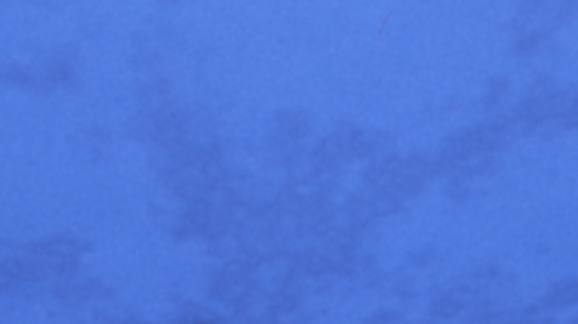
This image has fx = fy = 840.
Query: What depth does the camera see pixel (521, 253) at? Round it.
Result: ~0.22 m.
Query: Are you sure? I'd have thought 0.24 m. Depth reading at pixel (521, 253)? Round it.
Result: ~0.22 m.
